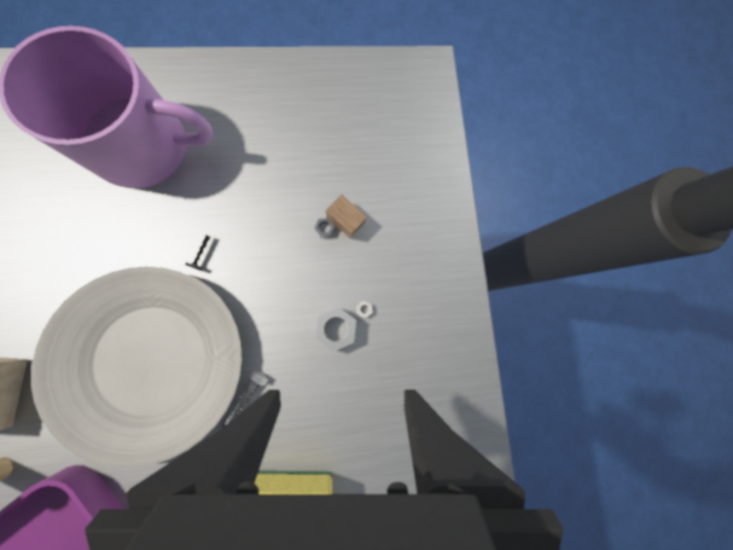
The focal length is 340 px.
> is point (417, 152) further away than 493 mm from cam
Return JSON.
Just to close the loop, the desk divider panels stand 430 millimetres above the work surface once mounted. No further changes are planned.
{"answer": false}
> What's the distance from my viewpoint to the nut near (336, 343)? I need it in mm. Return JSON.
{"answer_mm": 280}
